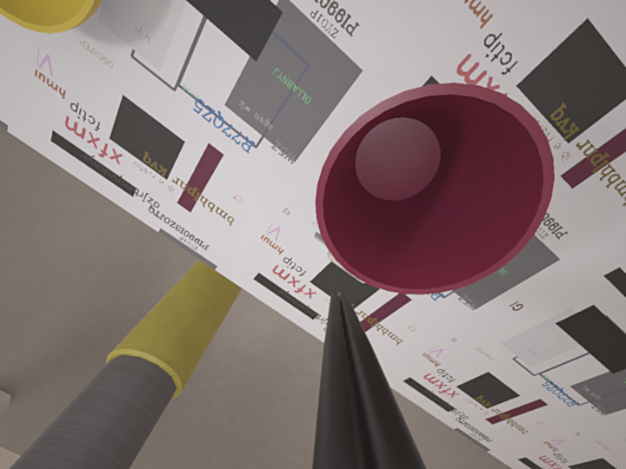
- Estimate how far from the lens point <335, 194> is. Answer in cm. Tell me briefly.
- Point <335, 194> is at a depth of 11.9 centimetres.
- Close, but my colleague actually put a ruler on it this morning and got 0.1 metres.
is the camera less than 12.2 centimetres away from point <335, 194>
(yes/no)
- yes
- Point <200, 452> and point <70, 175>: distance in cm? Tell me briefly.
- The direct distance between point <200, 452> and point <70, 175> works out to 178.8 centimetres.
